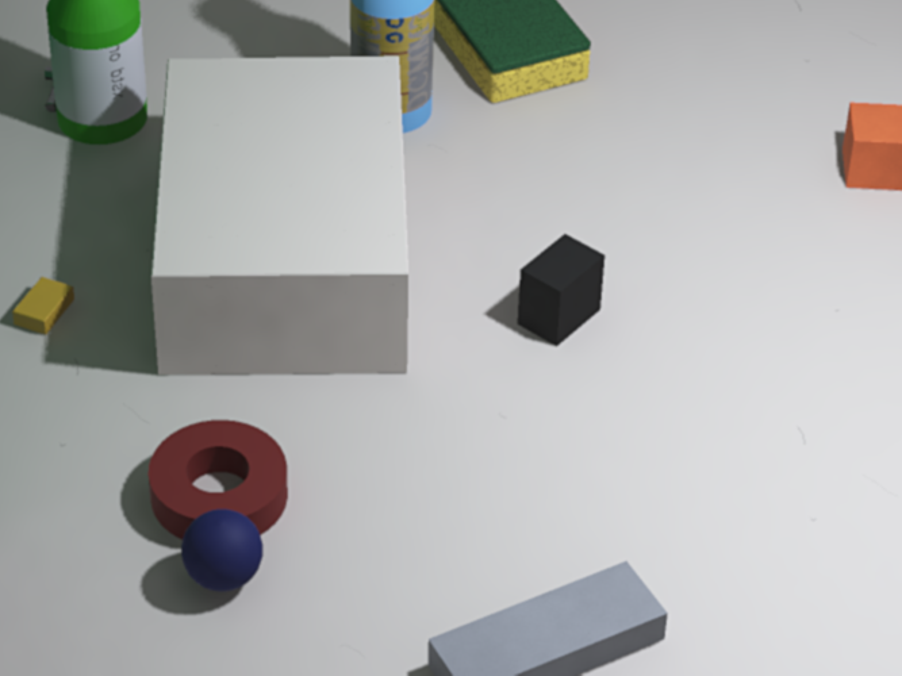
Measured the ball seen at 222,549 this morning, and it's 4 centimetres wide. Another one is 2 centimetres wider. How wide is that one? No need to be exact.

6 centimetres

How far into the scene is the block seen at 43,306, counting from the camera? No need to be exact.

Around 140 centimetres

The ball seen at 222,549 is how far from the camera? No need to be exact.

Around 122 centimetres

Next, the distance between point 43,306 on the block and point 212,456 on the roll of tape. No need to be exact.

Around 16 centimetres

